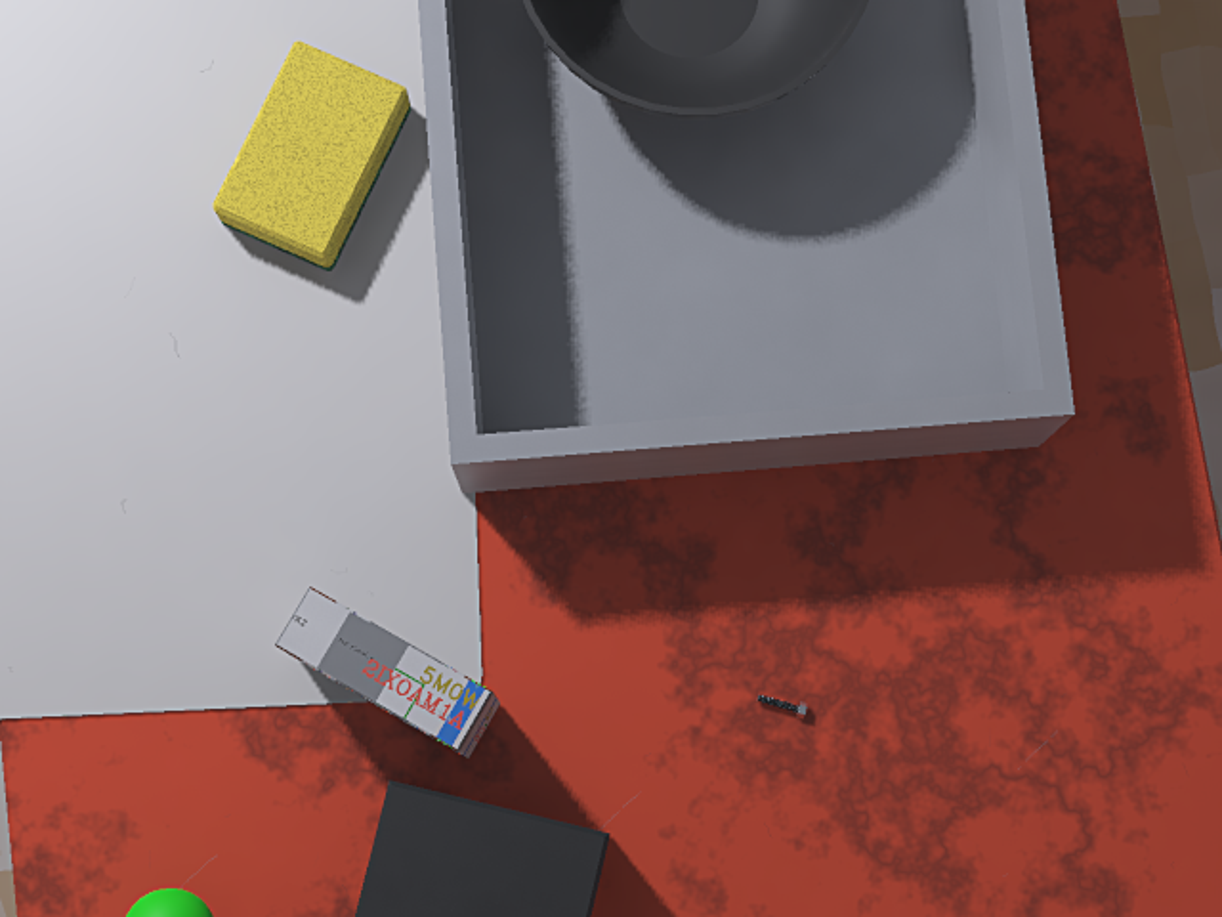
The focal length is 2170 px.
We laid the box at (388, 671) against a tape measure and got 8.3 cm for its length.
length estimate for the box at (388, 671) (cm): 8.3
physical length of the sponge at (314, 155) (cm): 8.2
